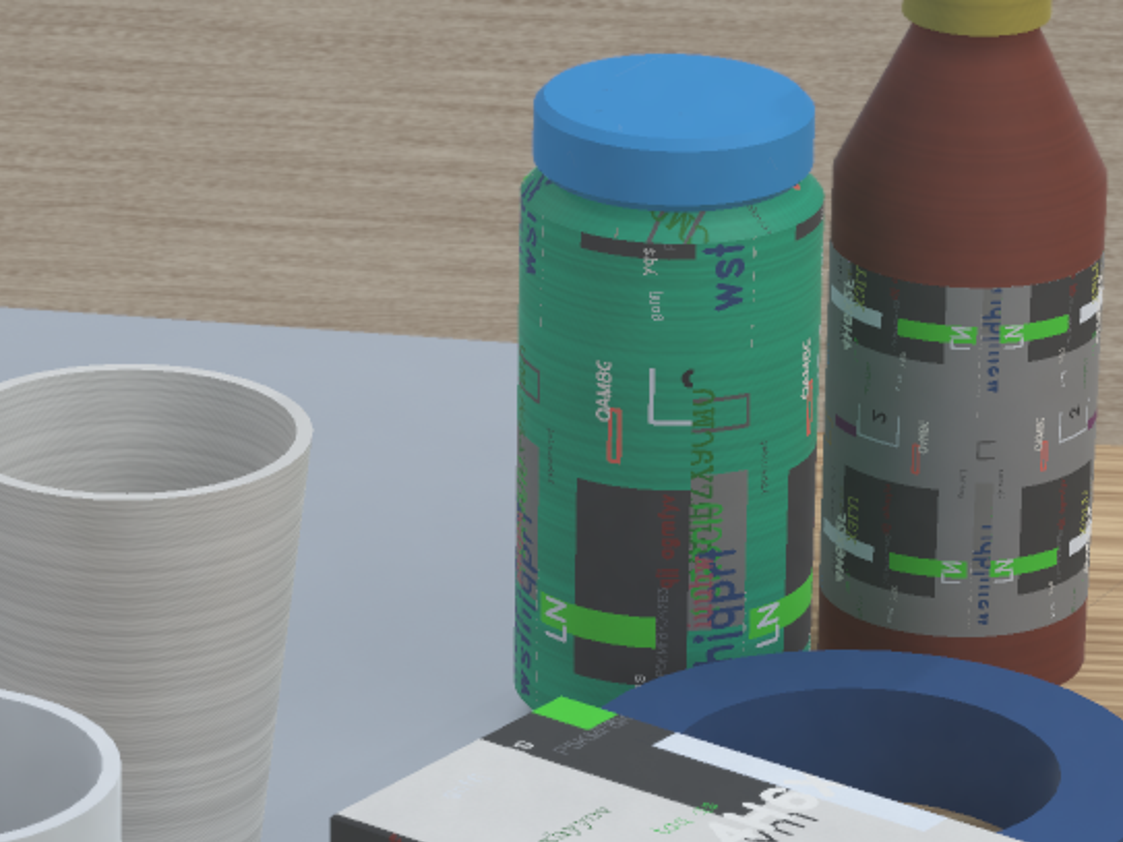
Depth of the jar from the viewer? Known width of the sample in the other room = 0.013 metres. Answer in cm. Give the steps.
True size ~ 5.9 cm
Opposite edges: (517, 380), (817, 384)
Size in the image = sqrt((817 - 517)**2 + (384 - 380)**2) = 300 px
Focal length ~ 7160 px
Distance from the camera = focal length * true size / size in the image = 7160 * 5.9 / 300 = 140.8 cm
